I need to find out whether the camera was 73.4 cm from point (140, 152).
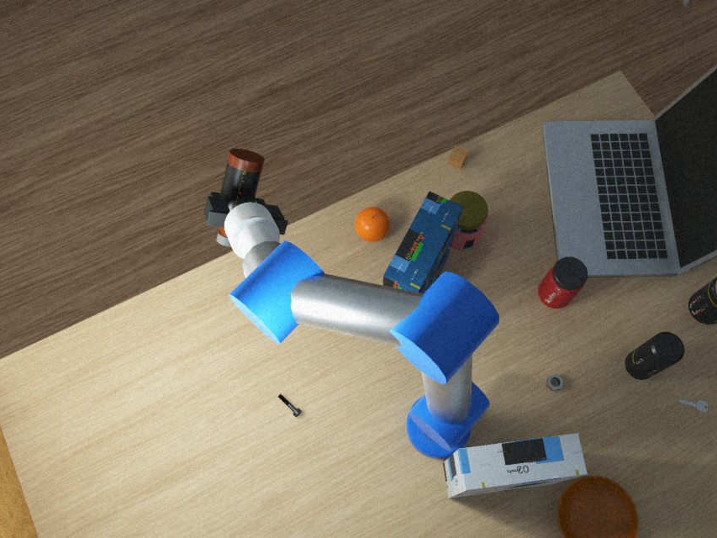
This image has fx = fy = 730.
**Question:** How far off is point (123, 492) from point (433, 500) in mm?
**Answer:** ~516 millimeters

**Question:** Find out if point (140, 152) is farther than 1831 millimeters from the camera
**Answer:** Yes

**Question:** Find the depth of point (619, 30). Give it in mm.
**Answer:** It's 2320 millimeters away.

